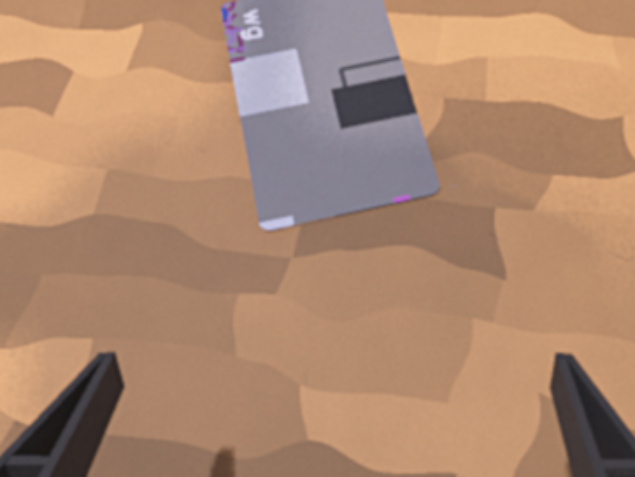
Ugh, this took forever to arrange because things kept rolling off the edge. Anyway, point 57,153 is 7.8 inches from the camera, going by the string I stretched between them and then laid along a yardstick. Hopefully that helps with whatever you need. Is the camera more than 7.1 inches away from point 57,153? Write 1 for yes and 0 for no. 1
